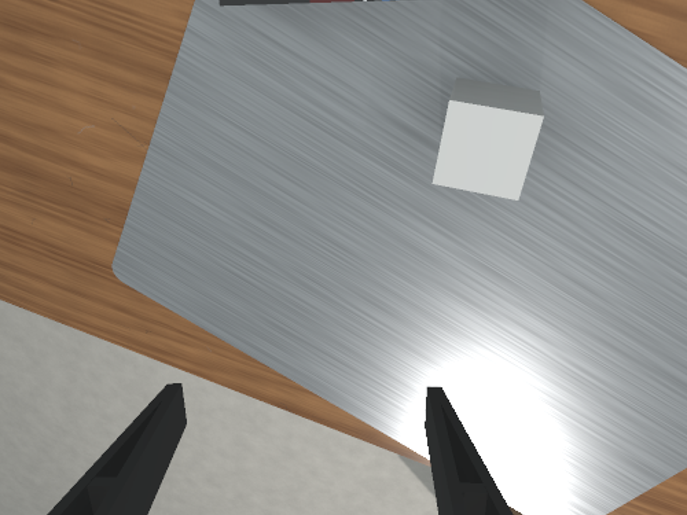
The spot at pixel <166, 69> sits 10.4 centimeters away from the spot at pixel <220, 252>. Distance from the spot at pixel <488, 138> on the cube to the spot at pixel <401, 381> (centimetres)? About 17.7 centimeters.
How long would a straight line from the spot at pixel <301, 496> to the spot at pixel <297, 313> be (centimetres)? About 190.2 centimeters.
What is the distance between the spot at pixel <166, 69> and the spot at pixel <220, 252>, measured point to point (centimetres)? 10.4 centimeters.
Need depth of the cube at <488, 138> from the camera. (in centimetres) About 21.1 centimeters.
